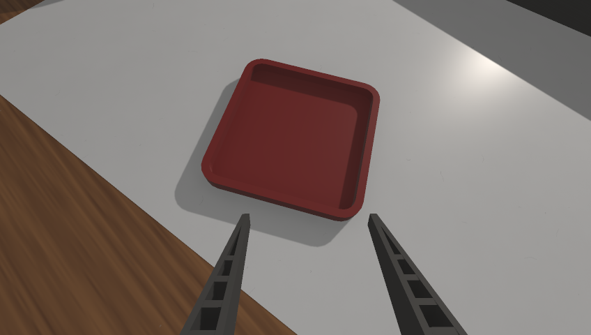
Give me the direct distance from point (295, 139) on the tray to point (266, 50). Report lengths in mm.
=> Roughly 102 millimeters.
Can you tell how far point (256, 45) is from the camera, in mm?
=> Somewhere near 252 millimeters.
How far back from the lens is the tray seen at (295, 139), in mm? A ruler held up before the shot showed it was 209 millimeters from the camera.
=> Depth: 209 millimeters.
